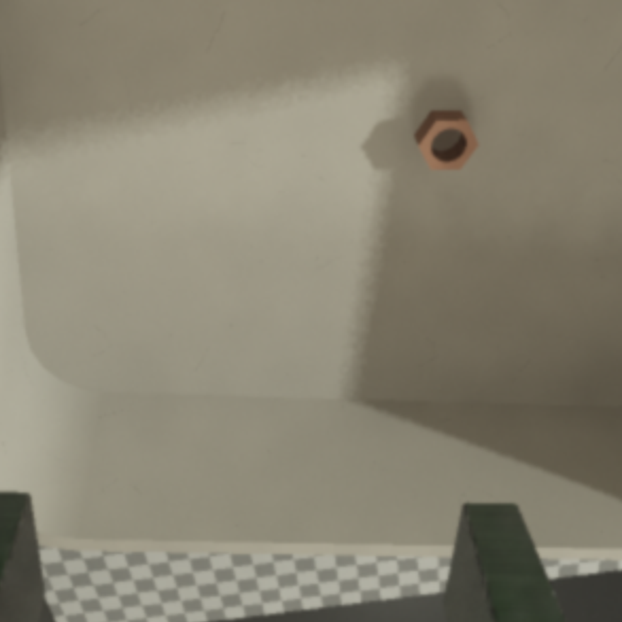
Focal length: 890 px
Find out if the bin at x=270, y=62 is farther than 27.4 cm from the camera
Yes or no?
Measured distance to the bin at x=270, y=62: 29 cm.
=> Yes.
